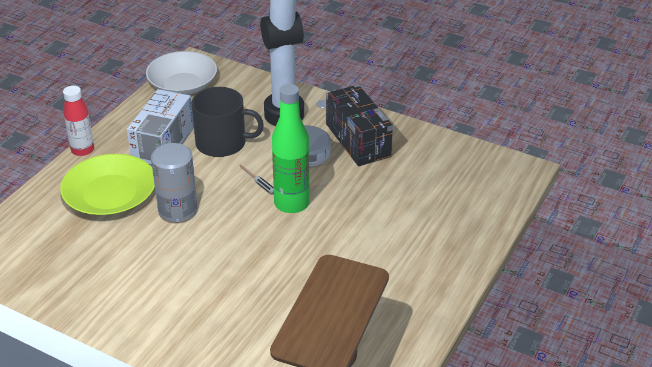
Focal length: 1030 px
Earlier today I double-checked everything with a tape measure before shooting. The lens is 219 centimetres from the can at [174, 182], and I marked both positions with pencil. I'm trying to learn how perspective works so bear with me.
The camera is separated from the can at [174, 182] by 219 centimetres.
